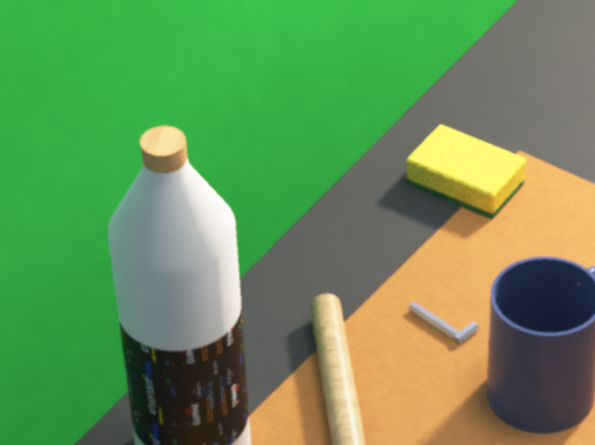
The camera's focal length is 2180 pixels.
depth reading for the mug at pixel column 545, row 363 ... 1.65 metres
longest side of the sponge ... 0.09 metres
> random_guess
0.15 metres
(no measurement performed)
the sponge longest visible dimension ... 0.09 metres
